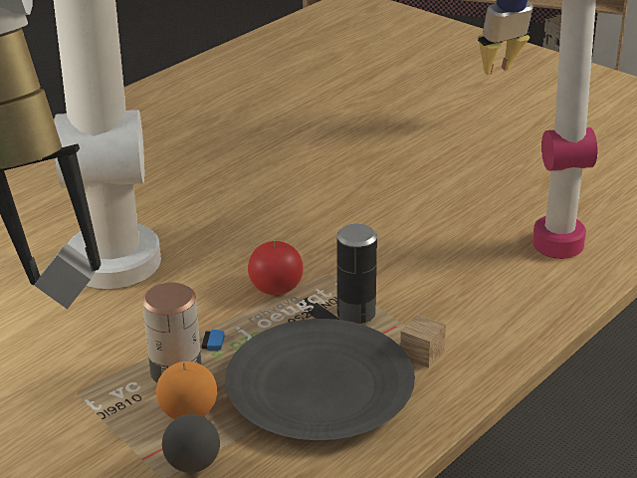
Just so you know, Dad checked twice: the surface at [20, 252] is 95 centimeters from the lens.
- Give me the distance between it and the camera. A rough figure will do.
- 95 centimeters
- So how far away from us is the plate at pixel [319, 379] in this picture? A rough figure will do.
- 119 centimeters
